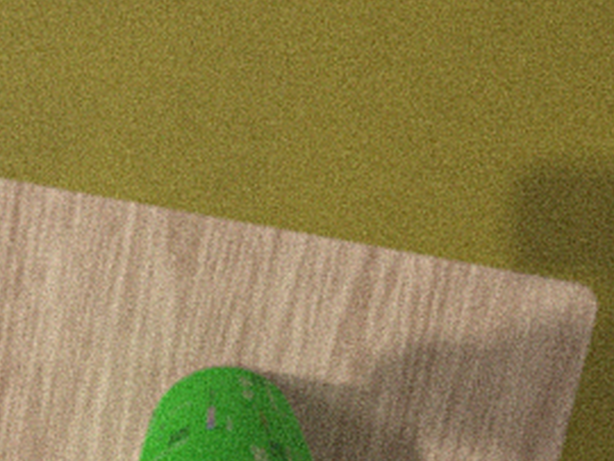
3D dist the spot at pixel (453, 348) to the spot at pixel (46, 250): 0.18 metres
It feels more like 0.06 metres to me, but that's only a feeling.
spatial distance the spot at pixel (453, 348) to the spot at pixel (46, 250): 0.18 metres
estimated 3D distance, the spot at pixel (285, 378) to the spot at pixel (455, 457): 0.09 metres
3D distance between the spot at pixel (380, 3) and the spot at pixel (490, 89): 0.06 metres
